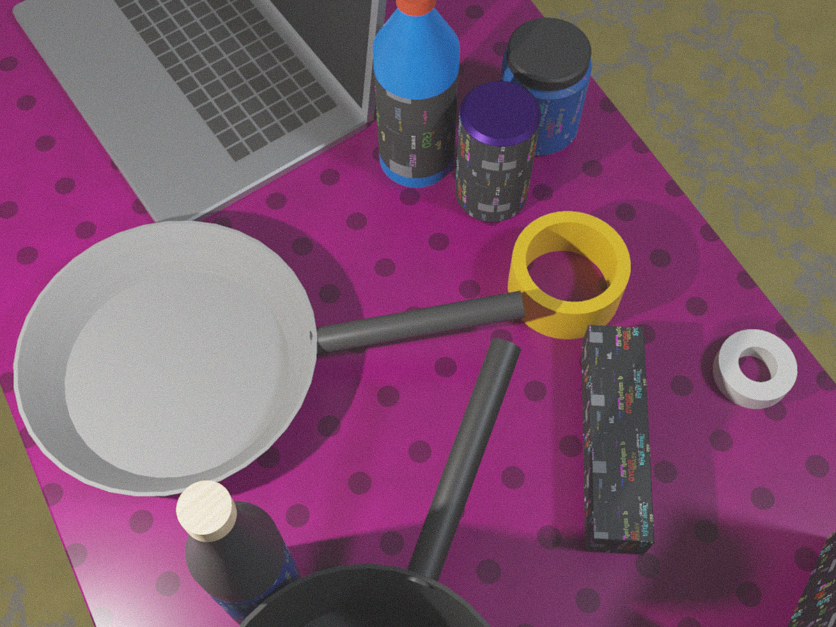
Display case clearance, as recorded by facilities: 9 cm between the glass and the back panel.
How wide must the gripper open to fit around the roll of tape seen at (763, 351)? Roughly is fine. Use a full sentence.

The width of the roll of tape seen at (763, 351) is 6 cm.

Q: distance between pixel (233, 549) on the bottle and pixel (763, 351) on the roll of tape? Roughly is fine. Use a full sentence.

A straight line from pixel (233, 549) on the bottle to pixel (763, 351) on the roll of tape would be 47 cm long.

